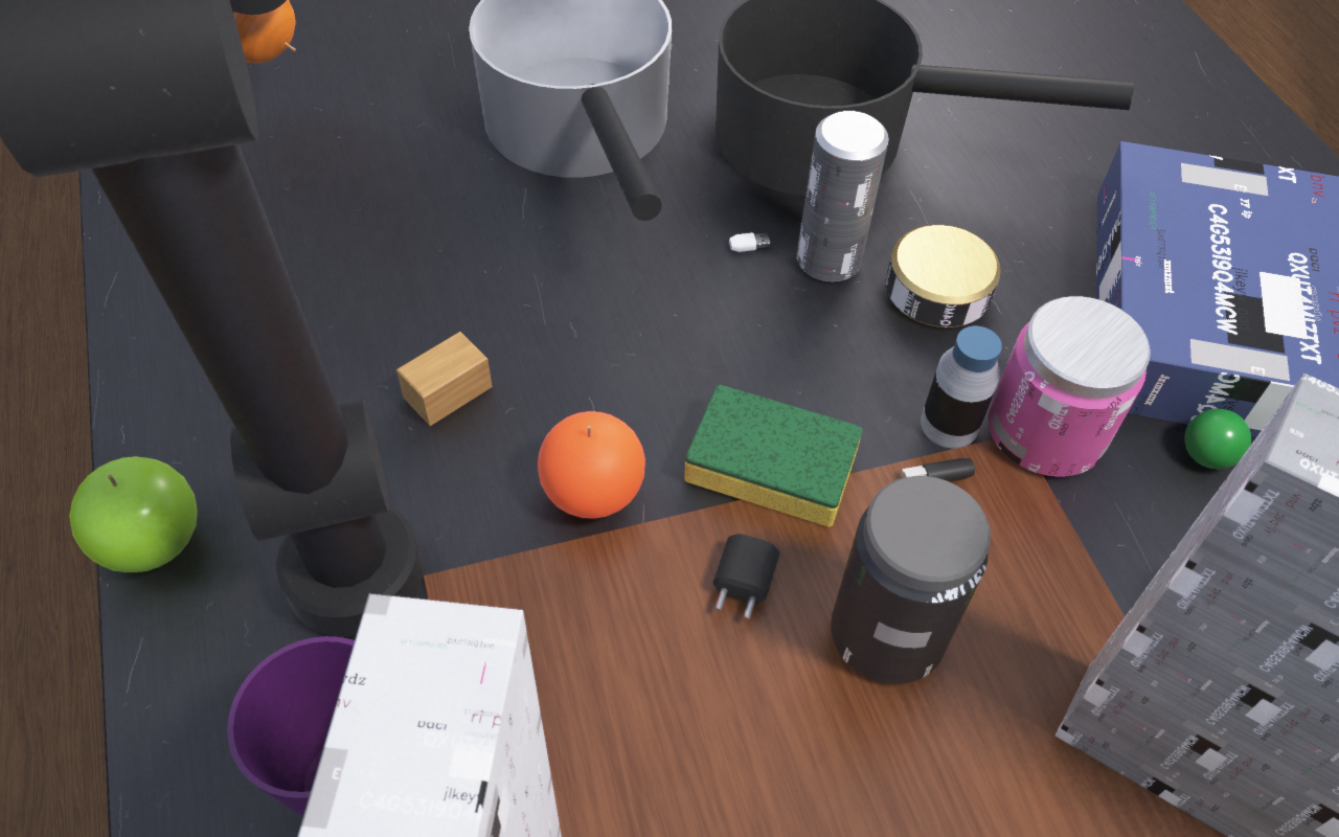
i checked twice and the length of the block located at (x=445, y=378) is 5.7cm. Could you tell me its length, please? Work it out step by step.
True size ~ 5.7 cm (given)
So the length is 5.7 cm.
